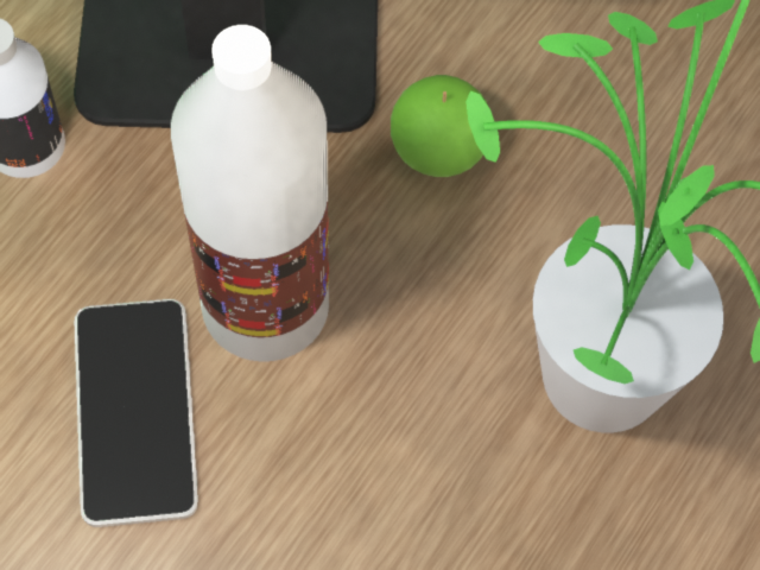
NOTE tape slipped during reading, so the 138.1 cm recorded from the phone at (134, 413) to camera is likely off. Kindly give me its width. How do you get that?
Distance ≈ 110.3 cm
Opposite edges: (77, 416), (192, 409)
Size in pixels = √((192 − 77)² + (416 − 409)²) = 115 px
Focal length ≈ 1660 px
Physical size = distance × size in pixels ÷ focal length = 110.3 × 115 ÷ 1660 = 7.6 cm
